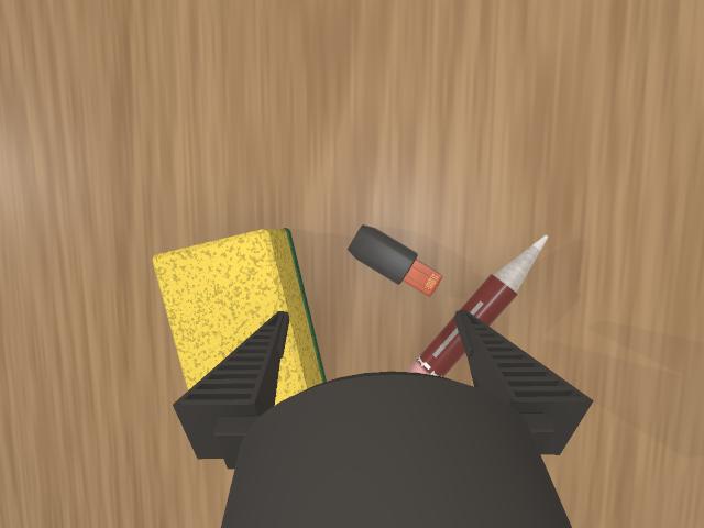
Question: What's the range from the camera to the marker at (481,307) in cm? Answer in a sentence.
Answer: I'd say 16.5 cm.

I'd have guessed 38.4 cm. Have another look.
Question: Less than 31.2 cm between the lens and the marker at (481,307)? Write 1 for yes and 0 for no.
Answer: 1

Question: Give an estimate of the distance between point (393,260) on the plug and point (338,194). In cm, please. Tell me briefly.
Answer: Looks like 4.4 cm.

